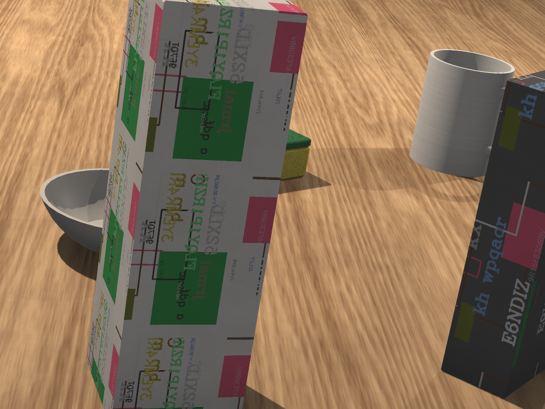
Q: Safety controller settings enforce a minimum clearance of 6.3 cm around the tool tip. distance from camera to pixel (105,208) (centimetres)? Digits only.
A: 62.3
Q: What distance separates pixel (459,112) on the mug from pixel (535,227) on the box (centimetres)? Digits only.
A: 40
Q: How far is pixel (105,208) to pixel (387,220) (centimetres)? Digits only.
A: 35.4
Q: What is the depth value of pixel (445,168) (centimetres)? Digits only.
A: 106.3
